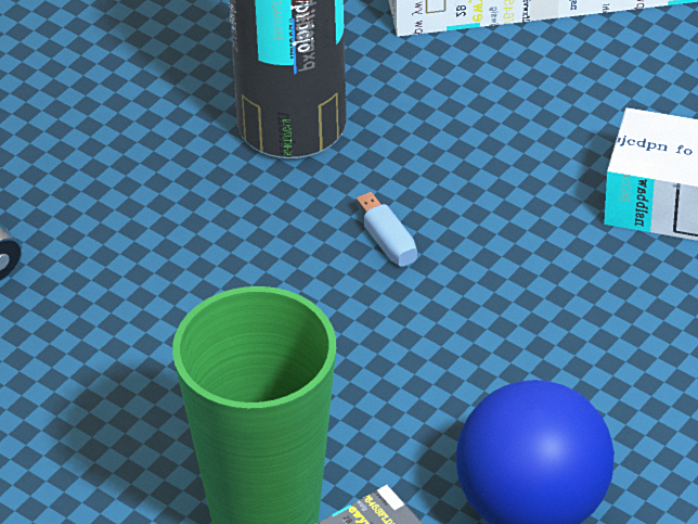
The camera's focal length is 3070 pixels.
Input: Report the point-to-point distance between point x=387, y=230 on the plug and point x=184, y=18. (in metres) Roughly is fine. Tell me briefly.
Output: That's roughly 0.2 m.
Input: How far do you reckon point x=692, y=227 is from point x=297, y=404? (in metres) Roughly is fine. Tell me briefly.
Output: The distance is about 0.3 m.
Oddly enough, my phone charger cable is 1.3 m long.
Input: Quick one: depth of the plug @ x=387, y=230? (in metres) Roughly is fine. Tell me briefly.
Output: That's 1.4 m.
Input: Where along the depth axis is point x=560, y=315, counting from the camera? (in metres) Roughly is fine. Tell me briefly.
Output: 1.4 m from the camera.
